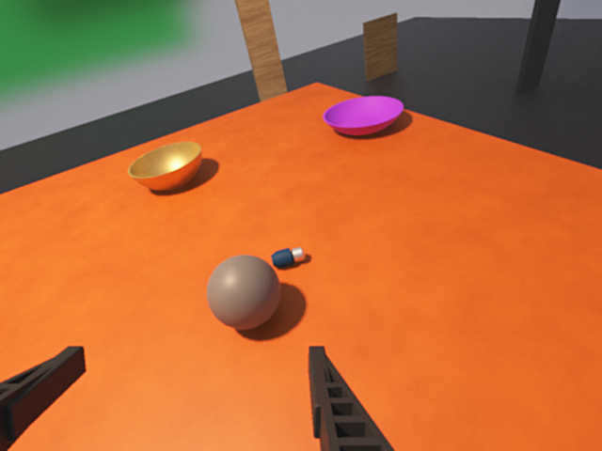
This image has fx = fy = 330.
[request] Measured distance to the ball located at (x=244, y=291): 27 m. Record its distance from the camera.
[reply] 27 m can't be right. It looks like about 26.6 cm.
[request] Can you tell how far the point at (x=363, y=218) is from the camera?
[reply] It's roughly 40.1 cm from the lens.
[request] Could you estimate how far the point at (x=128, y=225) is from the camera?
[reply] 48.8 cm from the camera.
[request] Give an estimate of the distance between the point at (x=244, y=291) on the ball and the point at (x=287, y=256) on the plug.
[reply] Straight line: 9 cm.
